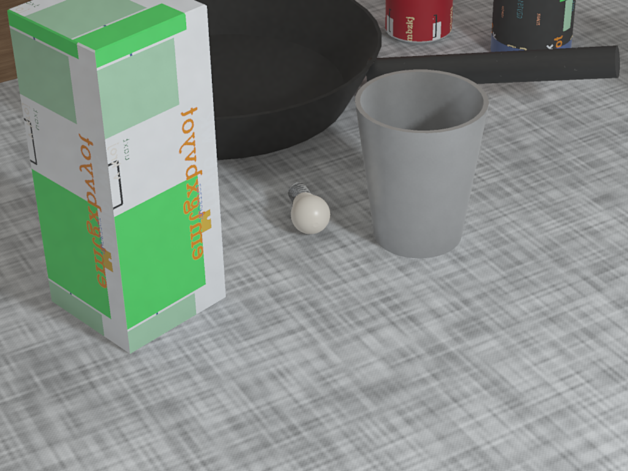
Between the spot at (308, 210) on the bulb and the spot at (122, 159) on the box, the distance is 17.4 centimeters.
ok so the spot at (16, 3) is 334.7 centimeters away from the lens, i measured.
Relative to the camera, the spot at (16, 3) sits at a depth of 334.7 centimeters.
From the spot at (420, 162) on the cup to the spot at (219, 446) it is 20.5 centimeters.
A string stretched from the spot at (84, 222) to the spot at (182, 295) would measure 7.5 centimeters.
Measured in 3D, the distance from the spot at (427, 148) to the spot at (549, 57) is 17.5 centimeters.
